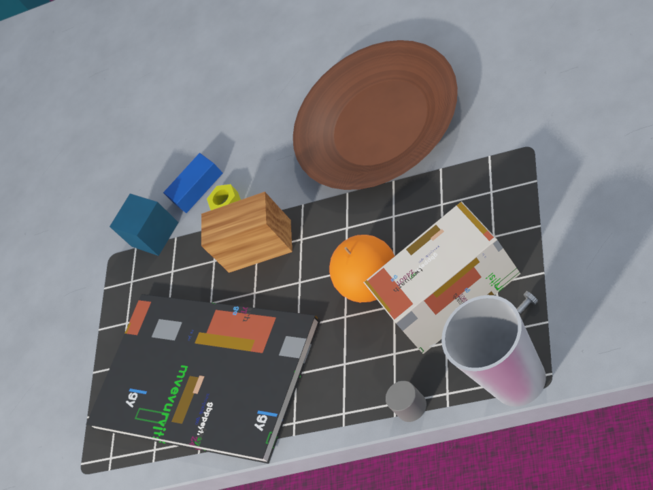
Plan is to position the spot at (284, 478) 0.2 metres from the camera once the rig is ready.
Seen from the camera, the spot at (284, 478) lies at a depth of 2.1 metres.
